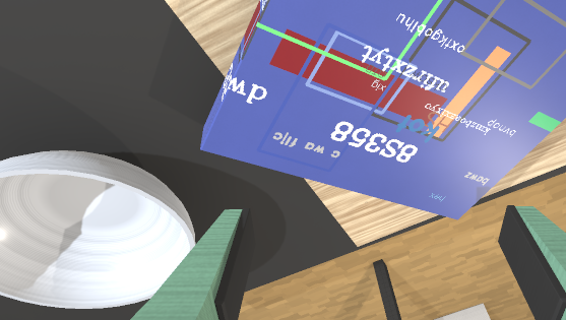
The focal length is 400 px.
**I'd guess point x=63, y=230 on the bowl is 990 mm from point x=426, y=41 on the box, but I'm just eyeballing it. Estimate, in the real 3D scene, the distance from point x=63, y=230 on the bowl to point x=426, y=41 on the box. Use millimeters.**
Approx. 253 mm

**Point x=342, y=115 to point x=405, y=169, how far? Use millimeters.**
Approx. 61 mm

